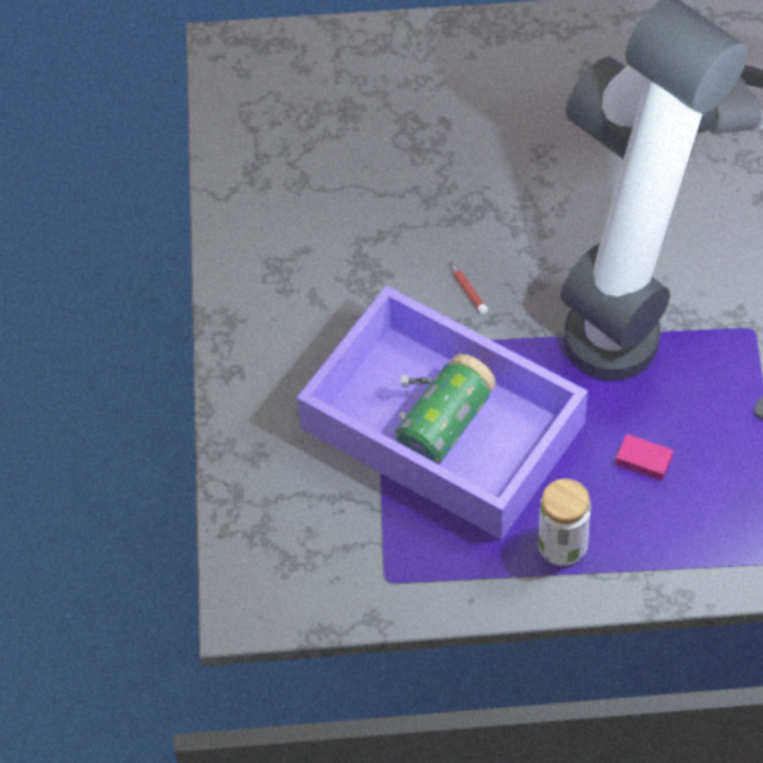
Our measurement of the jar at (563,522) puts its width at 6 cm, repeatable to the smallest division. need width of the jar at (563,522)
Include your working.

Real size ≈ 6.0 cm (your figure)
No estimate is needed, so the answer is 6.0 cm.
